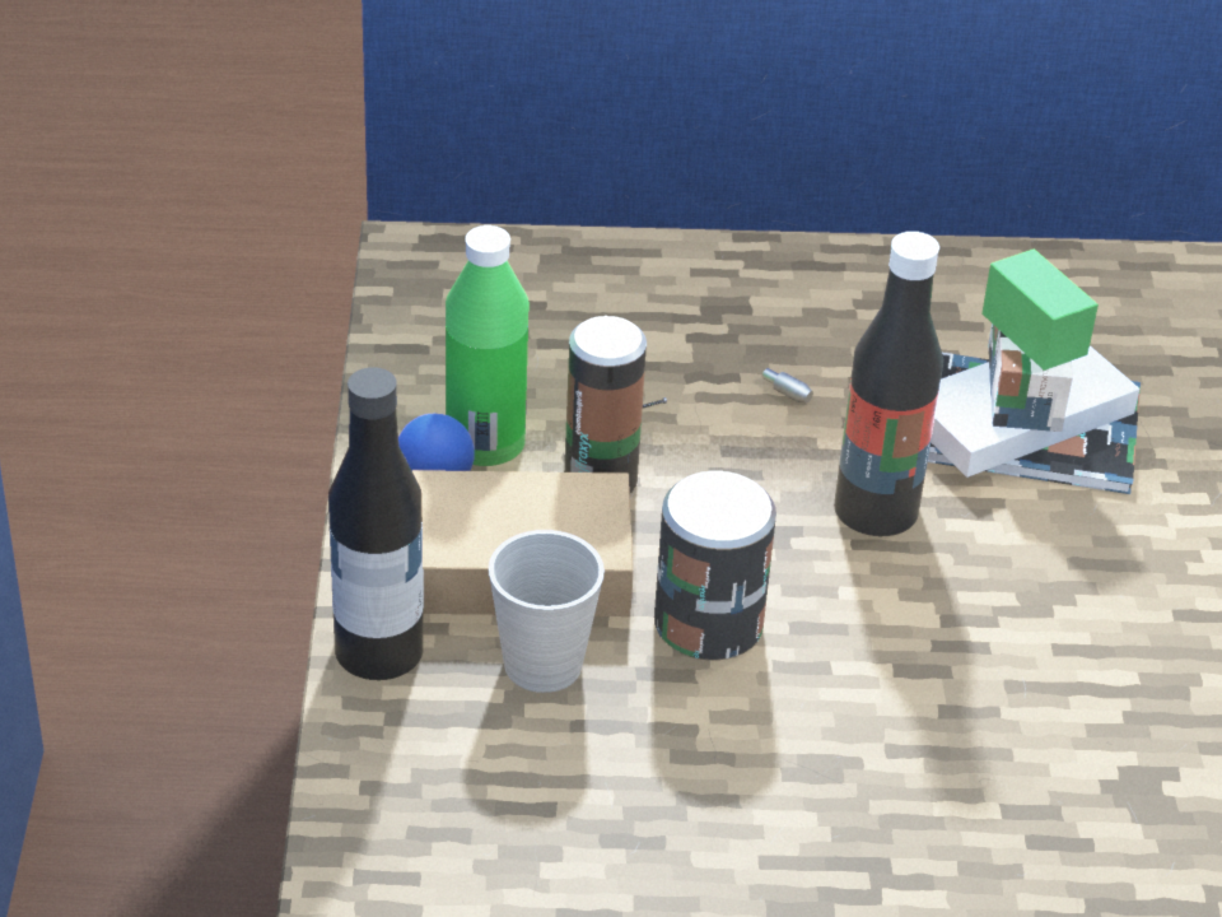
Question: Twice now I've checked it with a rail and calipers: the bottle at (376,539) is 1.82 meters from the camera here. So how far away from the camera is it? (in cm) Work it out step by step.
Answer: Depth ≈ 182.0 cm, as given
No estimate is needed, so the answer is 182.0 cm.
